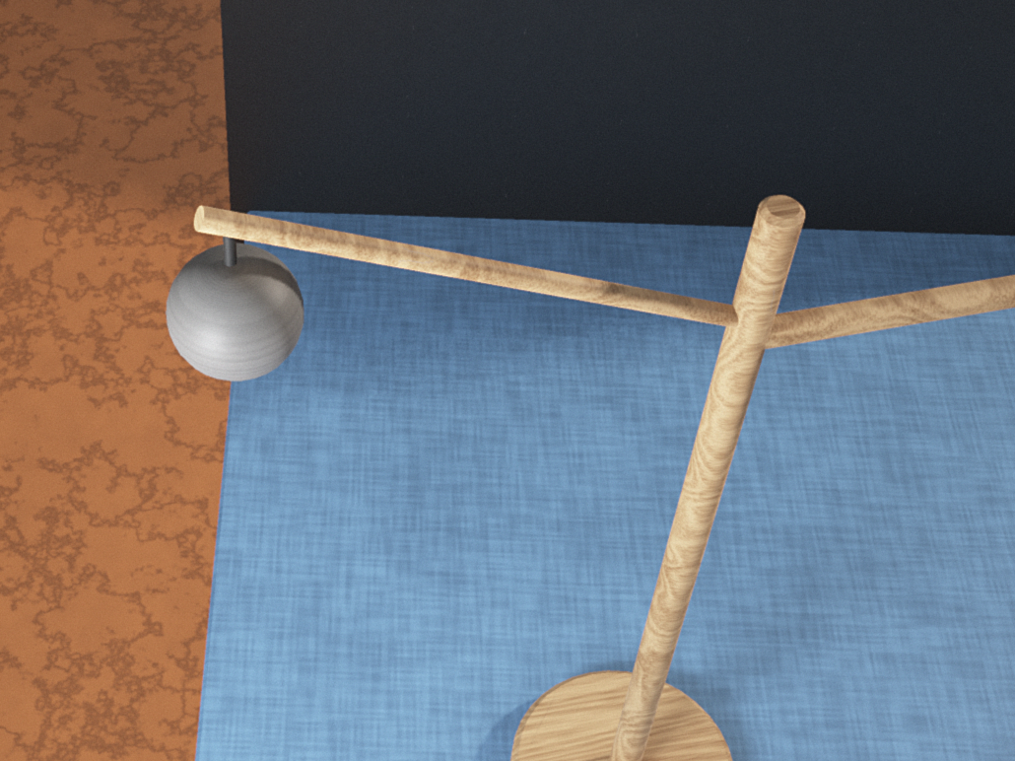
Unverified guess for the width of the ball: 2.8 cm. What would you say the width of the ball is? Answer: 3.8 cm.
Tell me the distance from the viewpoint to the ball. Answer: 47.7 cm.
